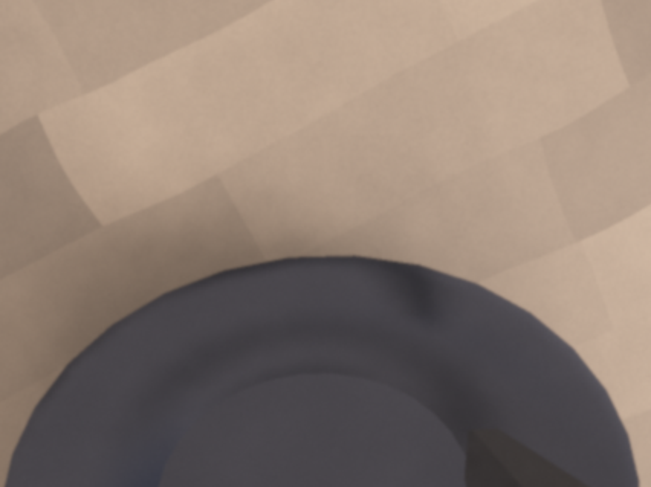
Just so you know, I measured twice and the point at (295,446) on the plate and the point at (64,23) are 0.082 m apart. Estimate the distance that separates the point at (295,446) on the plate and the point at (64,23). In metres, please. 0.082
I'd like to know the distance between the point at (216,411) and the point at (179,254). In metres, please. 0.03
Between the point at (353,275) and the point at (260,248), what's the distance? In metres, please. 0.018
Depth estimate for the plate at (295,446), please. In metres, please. 0.085
